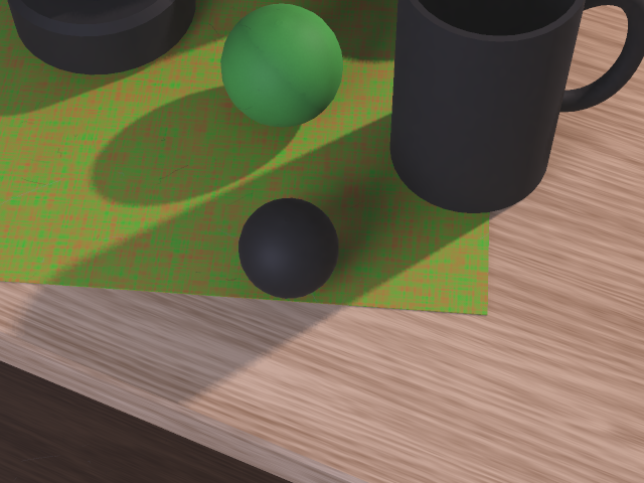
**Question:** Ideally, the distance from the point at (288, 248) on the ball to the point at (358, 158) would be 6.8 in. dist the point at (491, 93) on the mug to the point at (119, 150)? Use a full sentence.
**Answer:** Taking depth into account, the point at (491, 93) on the mug and the point at (119, 150) are 7.4 in apart.

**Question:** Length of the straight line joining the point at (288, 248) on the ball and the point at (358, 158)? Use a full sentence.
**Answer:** A straight line from the point at (288, 248) on the ball to the point at (358, 158) would be 3.6 in long.

